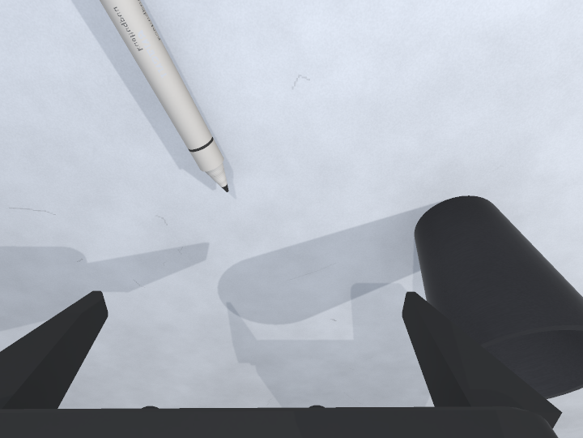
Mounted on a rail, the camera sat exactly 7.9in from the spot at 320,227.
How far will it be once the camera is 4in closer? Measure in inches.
3.9in

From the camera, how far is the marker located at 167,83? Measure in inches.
around 5.3in

